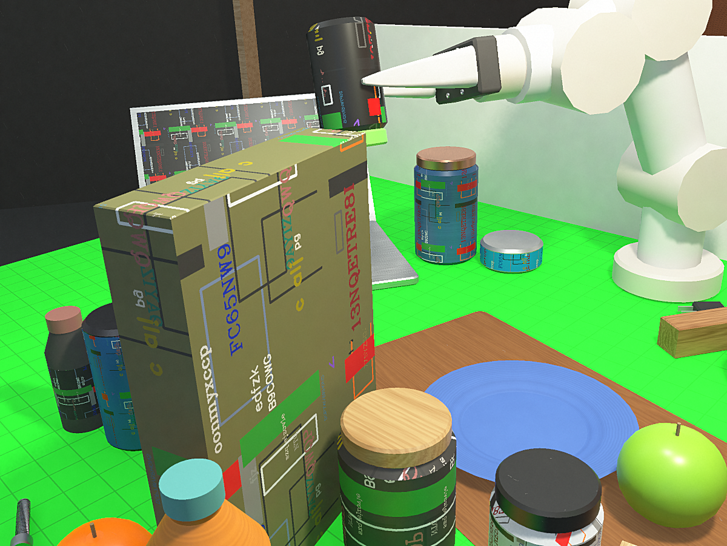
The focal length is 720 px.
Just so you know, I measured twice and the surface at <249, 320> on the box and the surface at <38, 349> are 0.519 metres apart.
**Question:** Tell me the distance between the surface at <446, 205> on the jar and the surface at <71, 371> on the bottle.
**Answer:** 0.52 metres.

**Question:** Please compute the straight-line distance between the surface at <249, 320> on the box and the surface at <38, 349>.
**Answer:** 0.519 metres.

